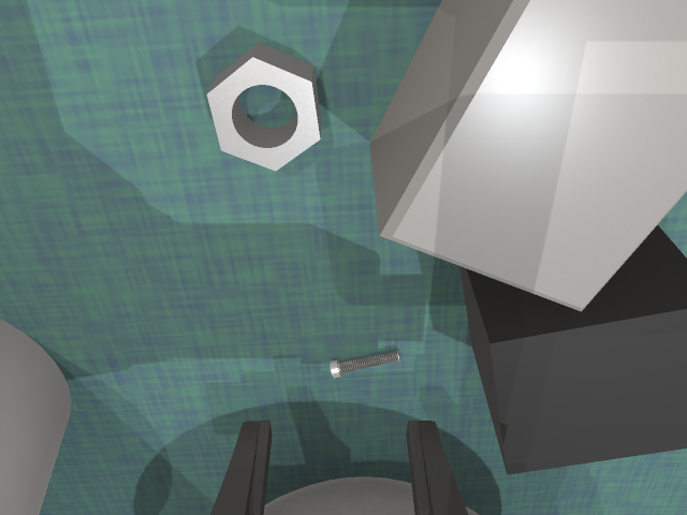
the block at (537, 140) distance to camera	8.1 cm
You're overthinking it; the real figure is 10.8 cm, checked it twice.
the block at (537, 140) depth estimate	10.8 cm
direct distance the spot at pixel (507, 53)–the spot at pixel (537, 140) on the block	1.8 cm
